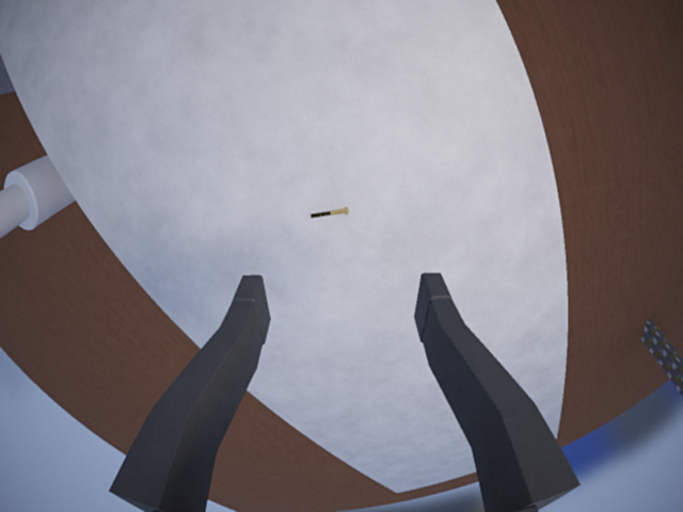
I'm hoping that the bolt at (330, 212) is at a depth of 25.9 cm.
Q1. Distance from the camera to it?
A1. Roughly 29.8 cm

